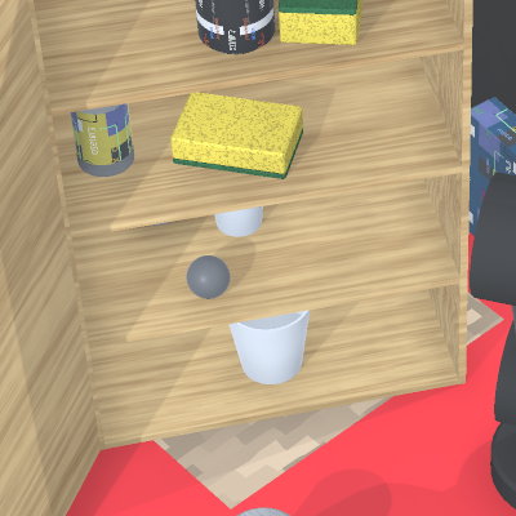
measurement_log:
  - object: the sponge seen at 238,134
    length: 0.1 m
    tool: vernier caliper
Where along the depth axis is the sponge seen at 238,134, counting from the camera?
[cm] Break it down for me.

Physical span ≈ 10.0 cm (from the question)
Opposite edges: (176, 126), (299, 144)
Span in pixels = sqrt((299 - 176)^2 + (144 - 126)^2) = 124 px
Focal length ≈ 2220 px
Distance from the camera = focal length * physical span / span in pixels = 2220 * 10.0 / 124 = 179.0 cm
